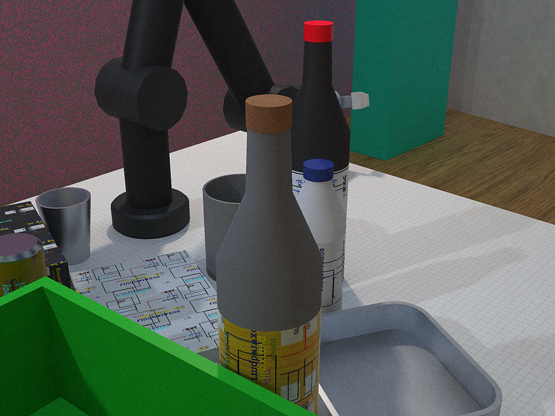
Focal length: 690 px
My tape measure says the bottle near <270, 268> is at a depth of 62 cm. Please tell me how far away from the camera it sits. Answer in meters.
0.62 metres
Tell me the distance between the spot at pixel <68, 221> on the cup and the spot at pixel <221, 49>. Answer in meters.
About 0.416 metres
